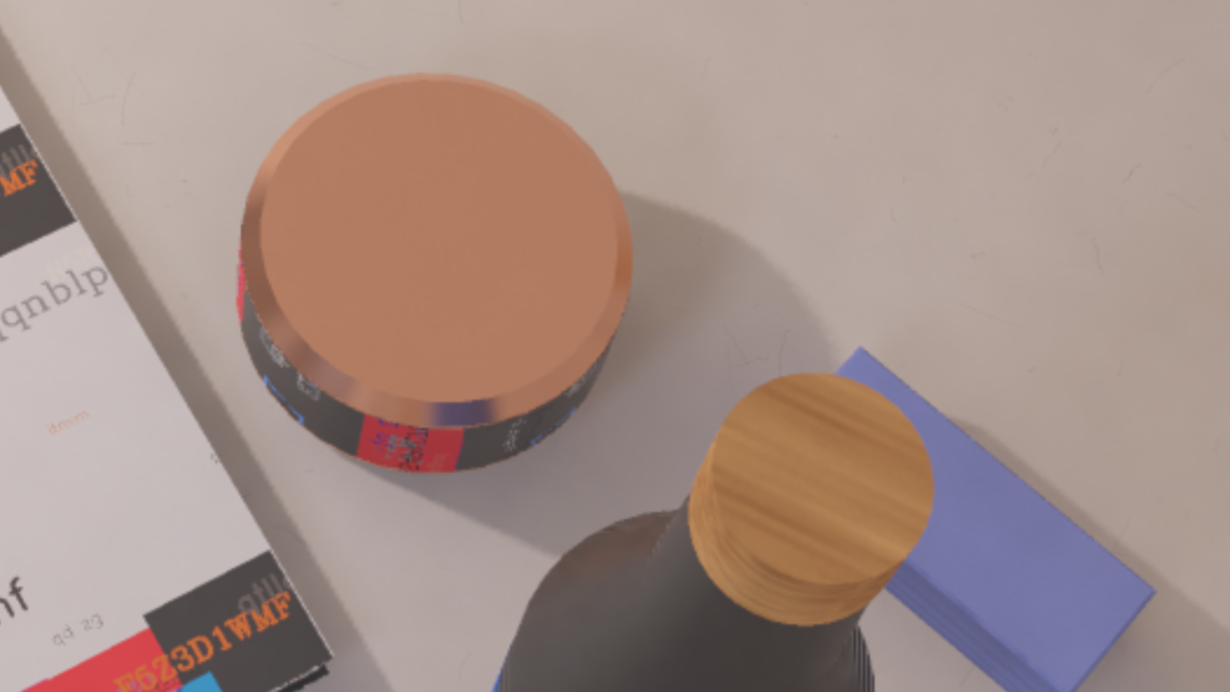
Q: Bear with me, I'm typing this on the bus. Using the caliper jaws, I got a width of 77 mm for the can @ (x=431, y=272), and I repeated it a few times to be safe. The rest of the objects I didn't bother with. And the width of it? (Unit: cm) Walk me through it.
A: Actual size = 7.7 cm (from the question)
Answer: 7.7 cm
